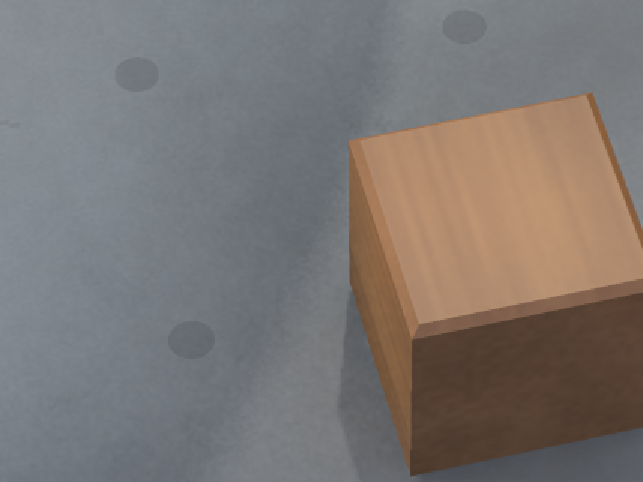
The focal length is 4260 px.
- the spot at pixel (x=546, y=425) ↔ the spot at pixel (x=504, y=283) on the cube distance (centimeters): 2.9
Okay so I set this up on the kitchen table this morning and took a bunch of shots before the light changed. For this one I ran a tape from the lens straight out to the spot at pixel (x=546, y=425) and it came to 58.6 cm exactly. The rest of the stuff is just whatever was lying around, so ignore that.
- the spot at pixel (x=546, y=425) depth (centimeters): 58.6
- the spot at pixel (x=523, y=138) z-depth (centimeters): 58.1
